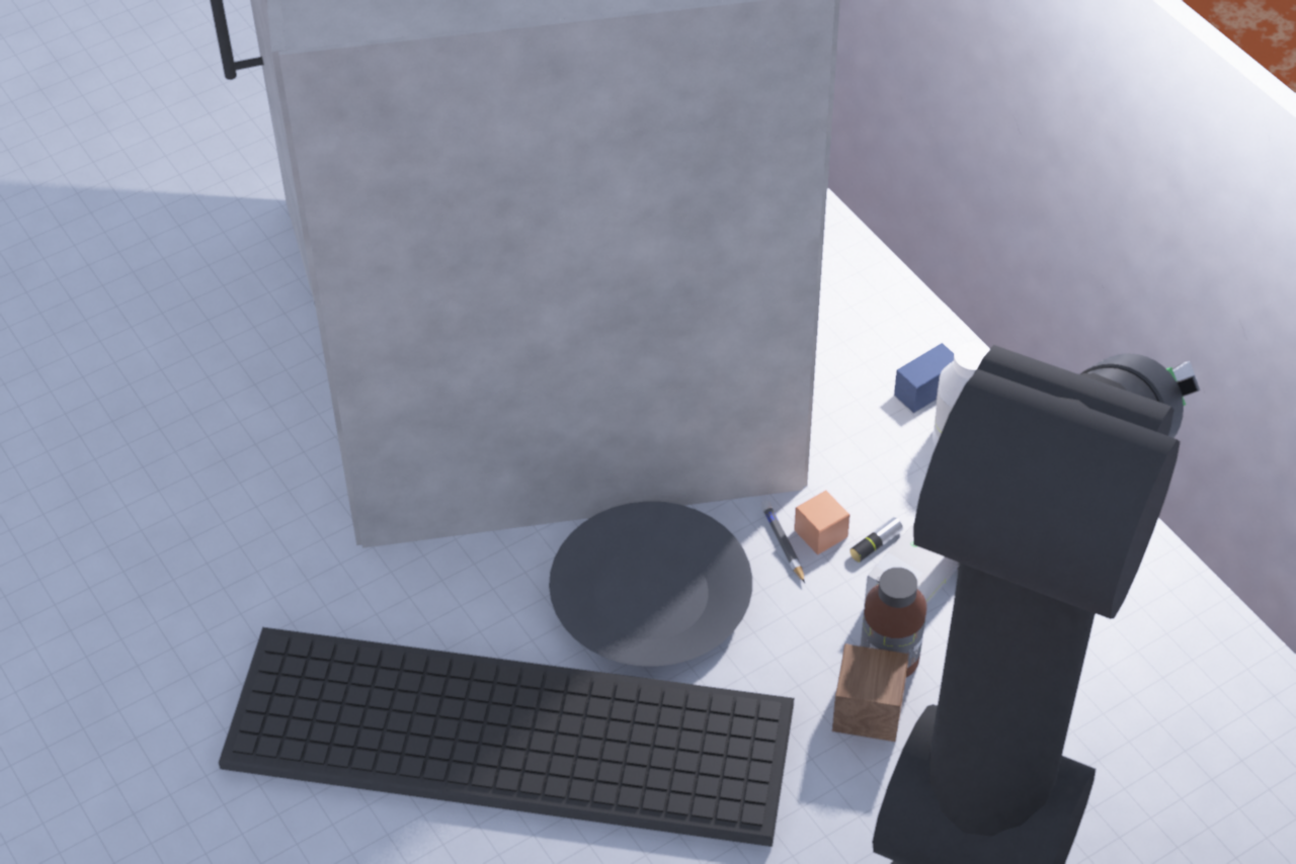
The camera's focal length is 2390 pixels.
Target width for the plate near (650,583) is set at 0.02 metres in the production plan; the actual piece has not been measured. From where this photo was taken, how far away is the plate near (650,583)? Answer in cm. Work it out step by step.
True size ≈ 16.5 cm
Edges: (550, 577), (751, 589)
Size in the image = √((751 - 550)² + (589 - 577)²) = 201 px
Depth = focal length · true size / size in the image = 2390 · 16.5 / 201 = 196.2 cm
